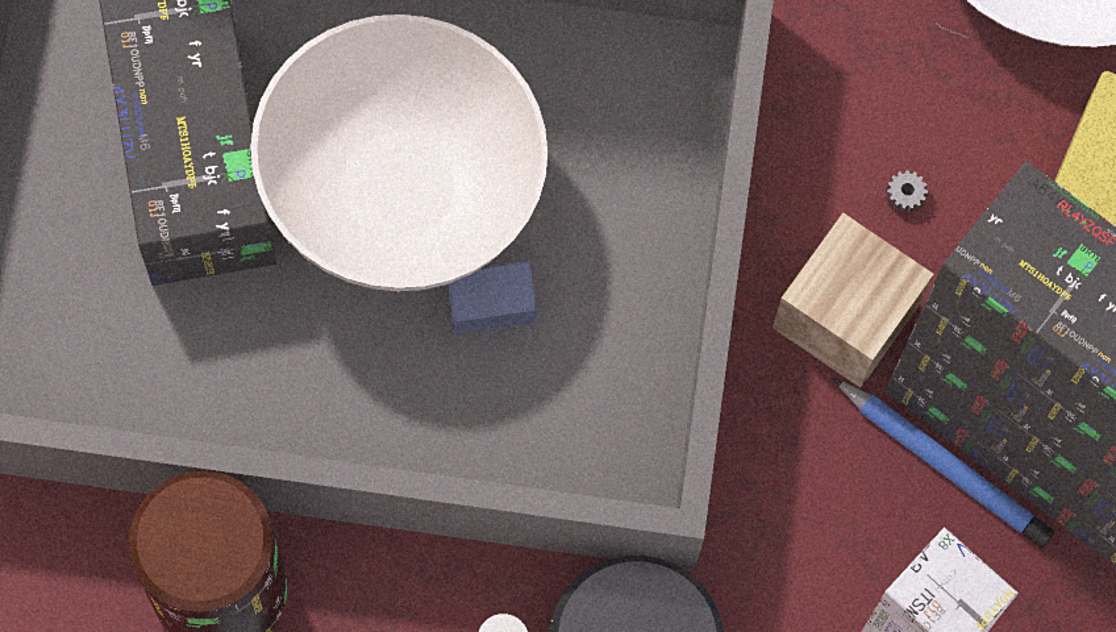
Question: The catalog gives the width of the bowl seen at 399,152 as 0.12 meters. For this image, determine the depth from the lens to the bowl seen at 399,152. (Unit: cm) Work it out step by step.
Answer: Real span ≈ 12.0 cm (from the question)
Edge pixels: (297, 50), (499, 252)
Apparent span = sqrt((499 - 297)^2 + (252 - 50)^2) = 286 px
Focal length ≈ 3310 px
Depth = focal length * real span / apparent span = 3310 * 12.0 / 286 = 138.9 cm
